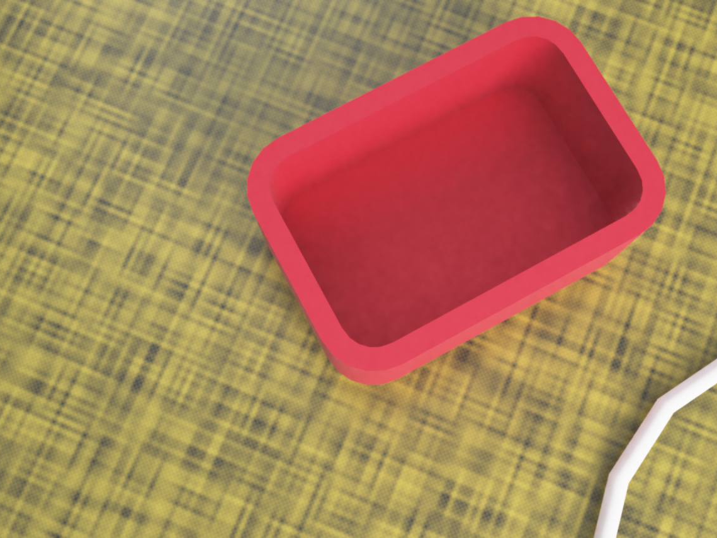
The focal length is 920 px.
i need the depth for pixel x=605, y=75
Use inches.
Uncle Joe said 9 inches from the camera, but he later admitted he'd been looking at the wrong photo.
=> approx. 11 inches
